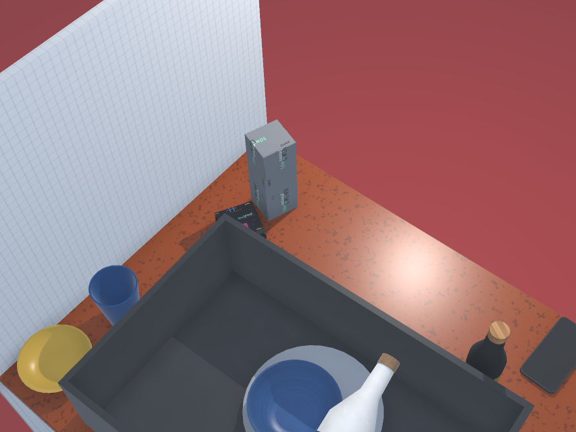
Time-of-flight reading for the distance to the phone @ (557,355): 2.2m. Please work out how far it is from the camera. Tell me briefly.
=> Depth: 2.2m.
